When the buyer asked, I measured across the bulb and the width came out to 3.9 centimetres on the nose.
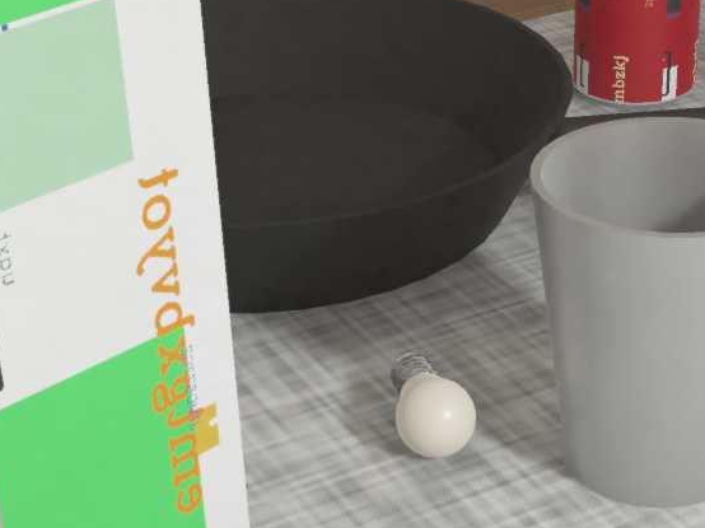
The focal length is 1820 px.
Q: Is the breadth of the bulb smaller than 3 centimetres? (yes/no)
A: no
